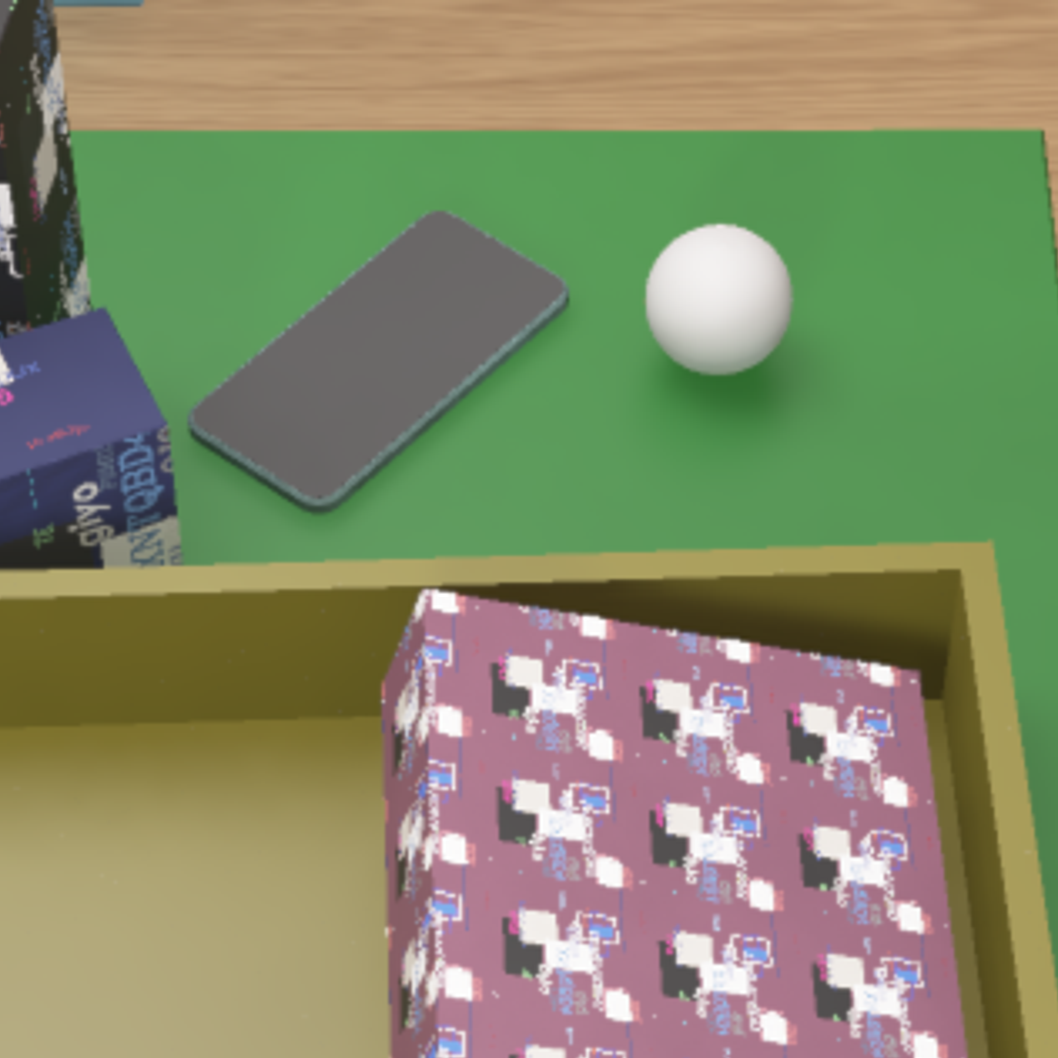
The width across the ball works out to 6 cm.
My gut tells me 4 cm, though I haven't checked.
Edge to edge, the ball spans 6 cm.
